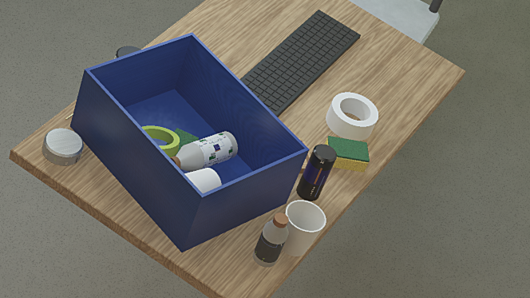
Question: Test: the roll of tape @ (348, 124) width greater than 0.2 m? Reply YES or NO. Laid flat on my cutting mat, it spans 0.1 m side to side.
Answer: NO

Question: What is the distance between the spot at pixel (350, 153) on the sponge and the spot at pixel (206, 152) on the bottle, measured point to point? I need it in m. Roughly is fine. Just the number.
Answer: 0.3

